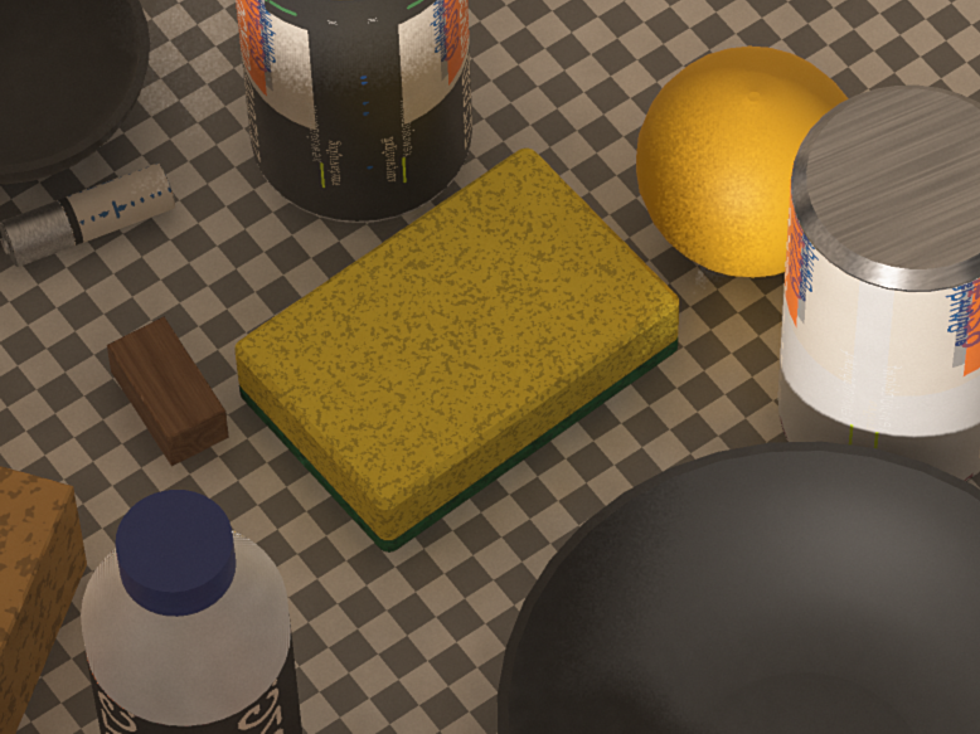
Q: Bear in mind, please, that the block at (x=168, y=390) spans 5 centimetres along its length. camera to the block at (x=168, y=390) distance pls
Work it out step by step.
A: Real size ~ 5.0 cm, as given
Endpoints: (131, 333), (205, 449)
Size in pixels = sqrt((205 - 131)**2 + (449 - 333)**2) = 138 px
Focal length ~ 5000 px
Depth = focal length * real size / size in pixels = 5000 * 5.0 / 138 = 181.2 cm
